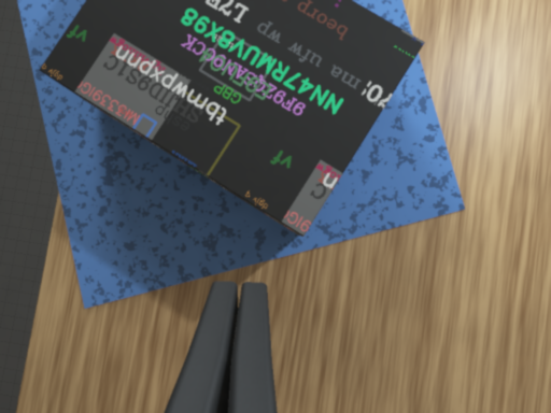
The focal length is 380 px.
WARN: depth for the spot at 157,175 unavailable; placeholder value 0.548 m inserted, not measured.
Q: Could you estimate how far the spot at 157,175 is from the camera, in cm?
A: Approximately 36.1 cm
